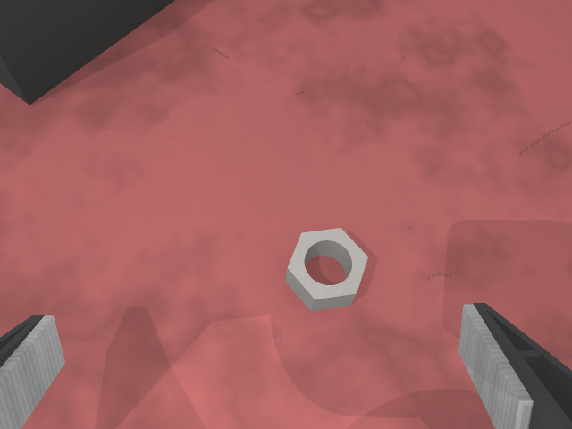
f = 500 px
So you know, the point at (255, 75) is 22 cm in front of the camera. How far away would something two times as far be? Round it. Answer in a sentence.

That comes to 44 cm.

